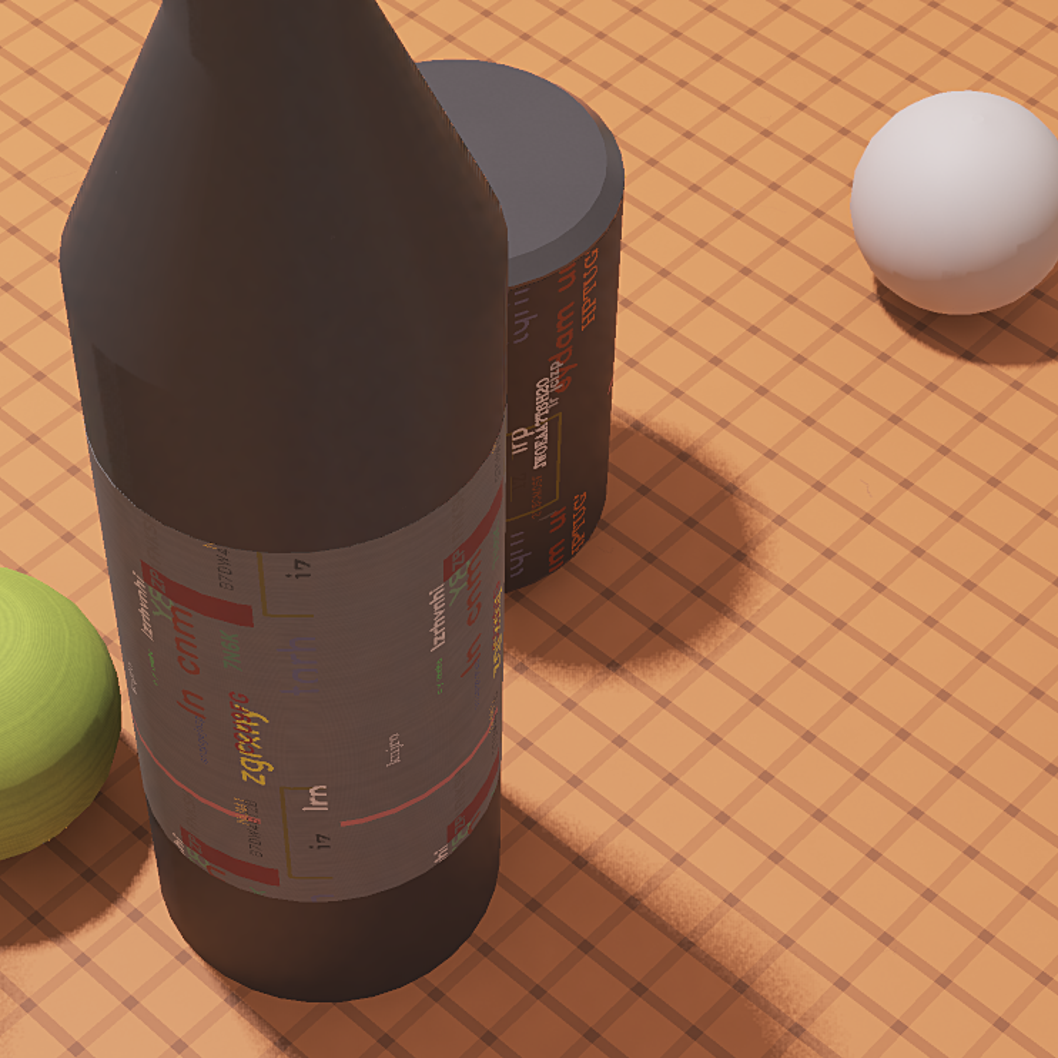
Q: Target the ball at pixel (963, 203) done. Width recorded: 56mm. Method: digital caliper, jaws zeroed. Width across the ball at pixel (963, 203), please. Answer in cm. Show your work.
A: True span ≈ 5.6 cm (given)
Answer: 5.6 cm
